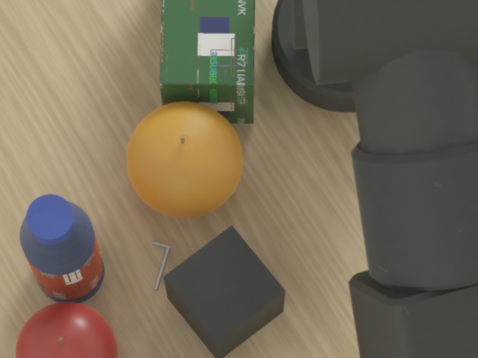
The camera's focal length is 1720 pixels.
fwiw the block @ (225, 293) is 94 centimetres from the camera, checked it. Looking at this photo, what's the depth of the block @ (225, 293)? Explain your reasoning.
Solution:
Distance from the camera = 94.0 cm (as stated)
Answer: 94.0 cm
